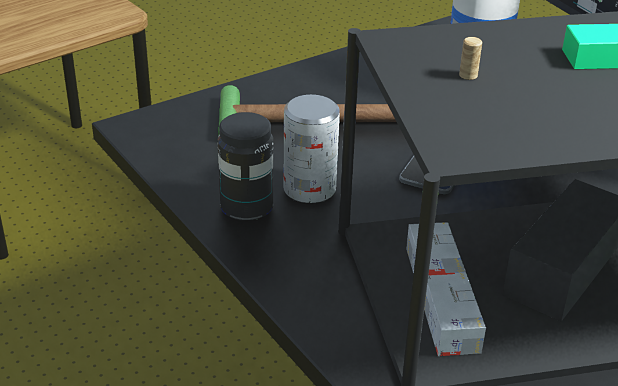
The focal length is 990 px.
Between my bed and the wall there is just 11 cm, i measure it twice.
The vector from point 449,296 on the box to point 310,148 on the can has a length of 26 cm.
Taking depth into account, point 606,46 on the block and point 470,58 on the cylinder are 14 cm apart.
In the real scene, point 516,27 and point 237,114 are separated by 34 cm, point to point.
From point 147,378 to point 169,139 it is 69 cm.
